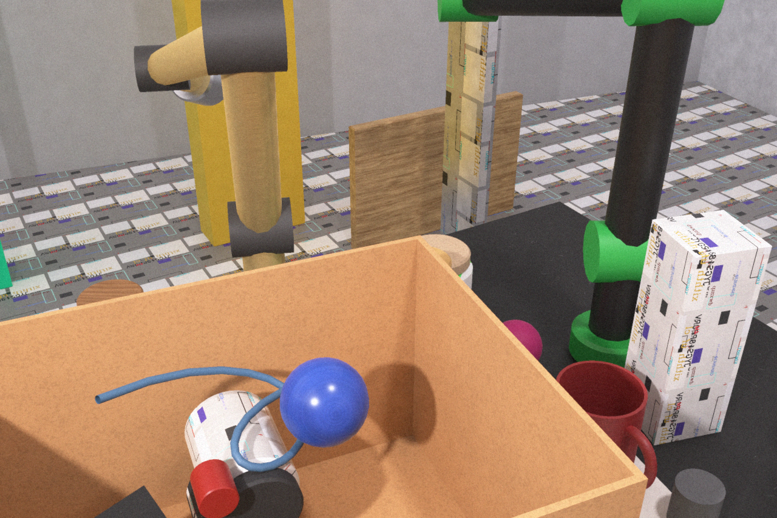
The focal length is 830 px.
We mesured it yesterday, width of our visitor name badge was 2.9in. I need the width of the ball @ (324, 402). Approximately 2.4in.
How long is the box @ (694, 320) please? Approximately 8.8in.
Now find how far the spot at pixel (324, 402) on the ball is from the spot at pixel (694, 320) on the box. Approximately 13.8in.
